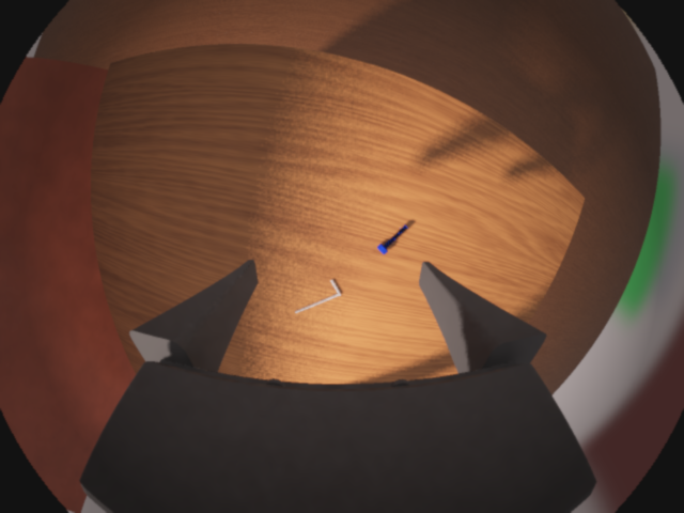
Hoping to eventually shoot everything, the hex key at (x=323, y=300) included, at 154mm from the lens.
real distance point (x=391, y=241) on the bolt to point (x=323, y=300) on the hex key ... 102mm
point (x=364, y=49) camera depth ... 794mm
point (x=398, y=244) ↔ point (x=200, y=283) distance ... 240mm
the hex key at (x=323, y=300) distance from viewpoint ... 261mm
